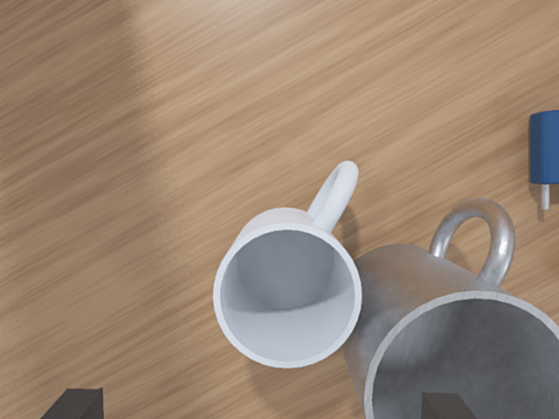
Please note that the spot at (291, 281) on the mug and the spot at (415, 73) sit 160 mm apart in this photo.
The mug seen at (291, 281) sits 297 mm from the camera.
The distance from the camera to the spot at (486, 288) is 187 mm.
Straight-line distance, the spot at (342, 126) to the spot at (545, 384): 182 mm.
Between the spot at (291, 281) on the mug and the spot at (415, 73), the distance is 160 mm.
